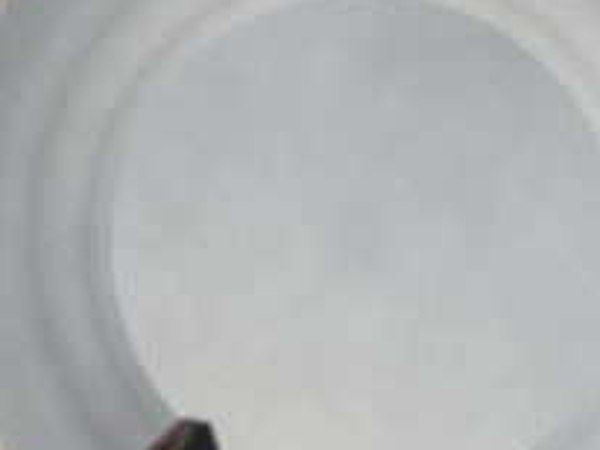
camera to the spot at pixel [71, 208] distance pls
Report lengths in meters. I'd estimate 0.173 m.
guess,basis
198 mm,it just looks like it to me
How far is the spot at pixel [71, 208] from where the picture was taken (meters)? Roughly 0.173 m from the viewpoint.
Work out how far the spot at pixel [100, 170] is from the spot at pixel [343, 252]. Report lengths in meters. Estimated: 0.067 m.
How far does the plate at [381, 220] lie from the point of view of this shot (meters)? Approximately 0.163 m.
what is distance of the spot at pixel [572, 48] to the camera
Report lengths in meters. Depth: 0.148 m.
